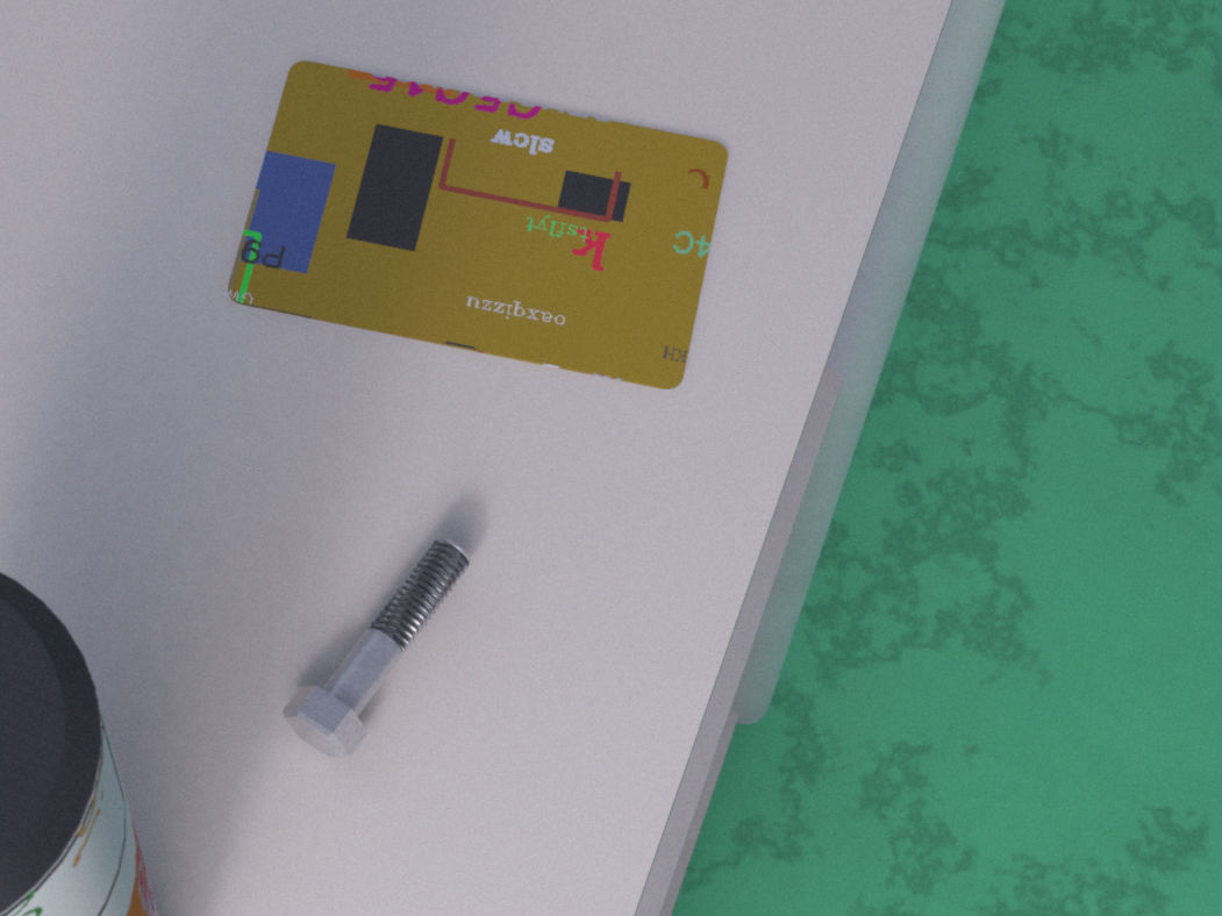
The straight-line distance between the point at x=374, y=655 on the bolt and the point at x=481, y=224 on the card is 9 cm.
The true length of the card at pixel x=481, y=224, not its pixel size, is 9 cm.
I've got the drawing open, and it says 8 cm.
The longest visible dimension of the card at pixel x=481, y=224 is 8 cm.
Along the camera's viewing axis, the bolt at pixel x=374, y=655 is 46 cm out.
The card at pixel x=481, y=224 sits 51 cm from the camera.
